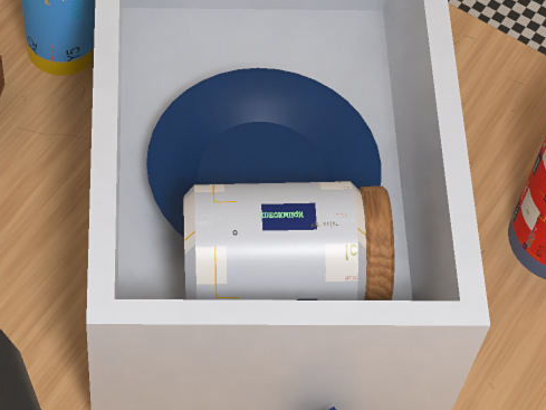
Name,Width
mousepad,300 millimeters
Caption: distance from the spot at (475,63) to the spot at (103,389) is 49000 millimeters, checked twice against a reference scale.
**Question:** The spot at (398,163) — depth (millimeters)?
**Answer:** 941 millimeters.

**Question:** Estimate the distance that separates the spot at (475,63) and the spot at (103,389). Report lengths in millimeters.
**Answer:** It looks closer to 344 millimeters, so I'd double-check that 49000 millimeters.

